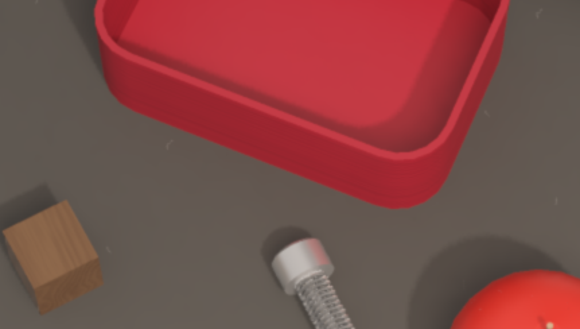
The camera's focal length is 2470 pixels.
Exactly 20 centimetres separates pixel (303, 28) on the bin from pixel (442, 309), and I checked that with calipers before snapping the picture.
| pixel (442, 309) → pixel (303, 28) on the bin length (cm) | 20 |
